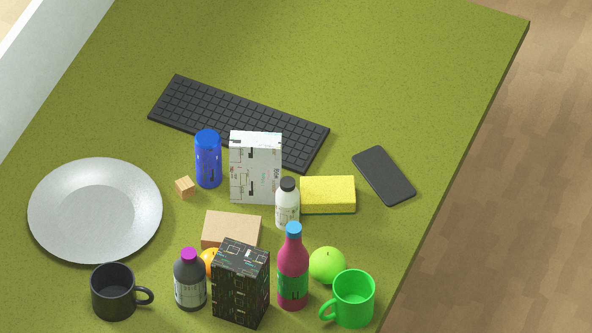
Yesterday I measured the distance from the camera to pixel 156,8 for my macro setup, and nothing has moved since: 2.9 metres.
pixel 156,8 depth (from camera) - 2.9 metres
